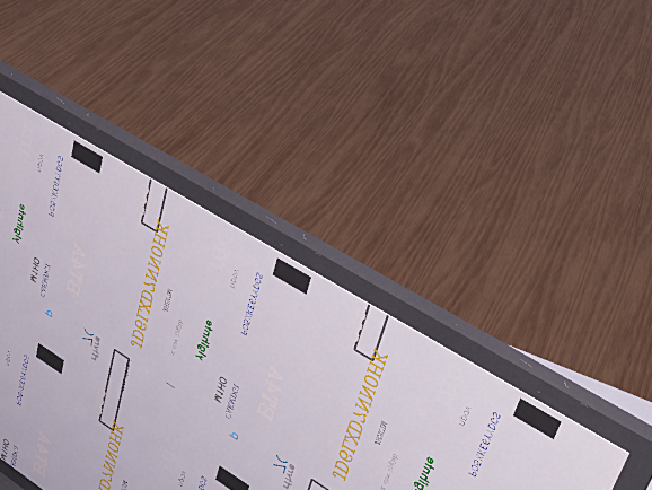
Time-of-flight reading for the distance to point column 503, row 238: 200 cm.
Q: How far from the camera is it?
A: 200 cm.
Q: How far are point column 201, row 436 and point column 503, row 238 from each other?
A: 153 cm.
